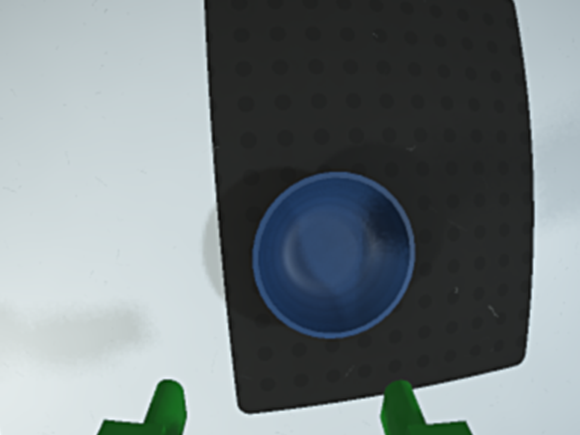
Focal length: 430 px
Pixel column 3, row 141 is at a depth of 8.9 inches.
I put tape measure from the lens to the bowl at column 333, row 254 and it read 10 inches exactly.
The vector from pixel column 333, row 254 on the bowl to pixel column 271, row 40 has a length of 5.2 inches.
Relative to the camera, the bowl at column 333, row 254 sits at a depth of 10 inches.
